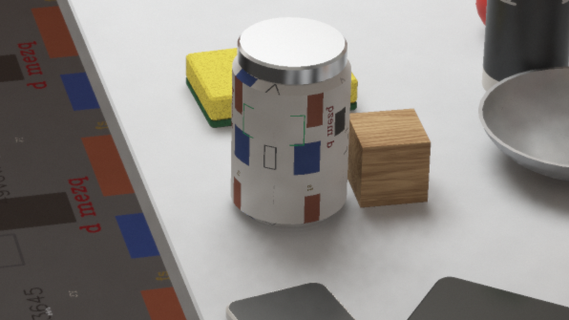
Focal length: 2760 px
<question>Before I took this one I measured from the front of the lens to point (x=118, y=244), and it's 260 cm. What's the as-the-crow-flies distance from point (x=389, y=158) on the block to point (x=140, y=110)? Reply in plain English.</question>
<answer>Going straight from point (x=389, y=158) on the block to point (x=140, y=110) covers 17 cm.</answer>
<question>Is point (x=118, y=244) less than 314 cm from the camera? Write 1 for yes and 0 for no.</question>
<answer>1</answer>
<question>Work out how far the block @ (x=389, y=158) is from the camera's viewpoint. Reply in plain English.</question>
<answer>The block @ (x=389, y=158) sits 148 cm from the camera.</answer>
